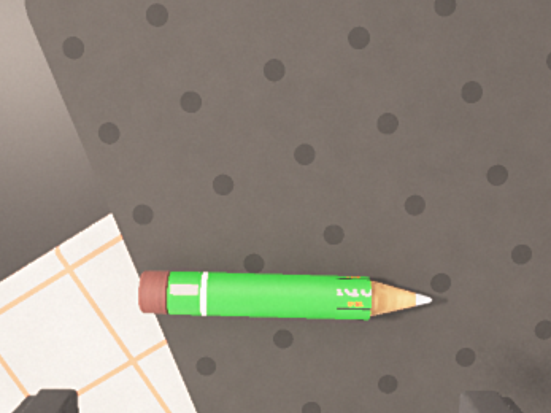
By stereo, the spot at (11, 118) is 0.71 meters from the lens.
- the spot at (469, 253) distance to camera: 0.2 meters
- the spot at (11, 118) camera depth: 0.71 meters
